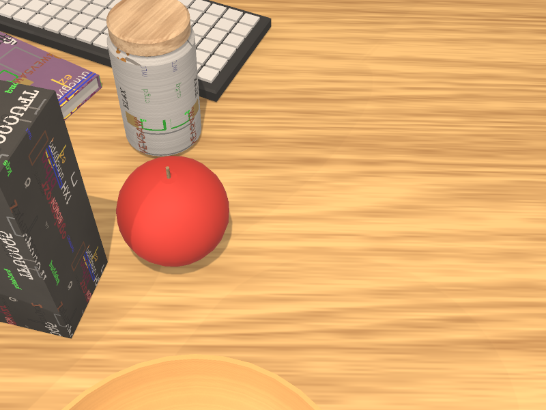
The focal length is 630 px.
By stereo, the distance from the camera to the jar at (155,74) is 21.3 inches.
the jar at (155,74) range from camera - 21.3 inches
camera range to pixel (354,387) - 19.2 inches
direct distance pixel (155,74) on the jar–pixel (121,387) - 10.3 inches
